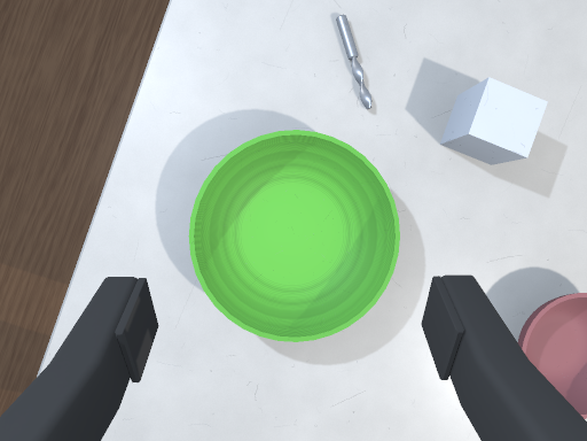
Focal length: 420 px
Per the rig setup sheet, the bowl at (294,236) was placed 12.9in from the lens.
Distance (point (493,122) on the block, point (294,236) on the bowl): 6.5in.
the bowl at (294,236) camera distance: 12.9in.
